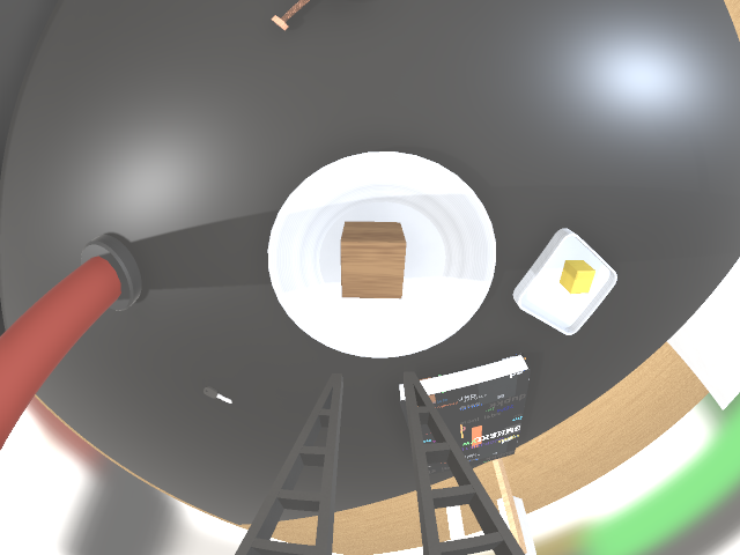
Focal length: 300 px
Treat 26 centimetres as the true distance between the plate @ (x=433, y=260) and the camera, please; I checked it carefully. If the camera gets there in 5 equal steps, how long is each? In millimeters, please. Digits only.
52

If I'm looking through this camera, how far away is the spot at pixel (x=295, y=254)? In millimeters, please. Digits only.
248

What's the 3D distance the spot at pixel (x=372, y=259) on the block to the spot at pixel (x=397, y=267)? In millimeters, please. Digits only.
18

